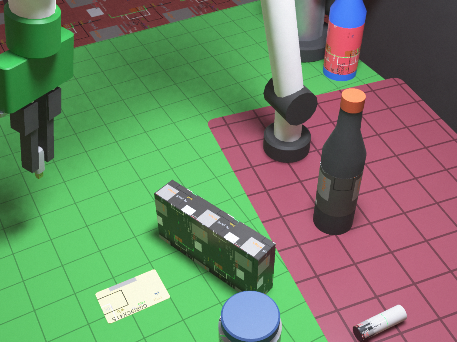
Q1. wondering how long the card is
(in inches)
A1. 3.3 in or so.

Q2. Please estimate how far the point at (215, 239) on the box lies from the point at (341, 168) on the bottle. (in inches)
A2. Looks like 7.5 in.

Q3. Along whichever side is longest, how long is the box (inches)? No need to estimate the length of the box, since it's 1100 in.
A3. 1100 in can't be right. It looks like about 7.4 in.

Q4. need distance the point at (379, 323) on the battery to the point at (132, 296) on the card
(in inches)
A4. Roughly 12.7 in.

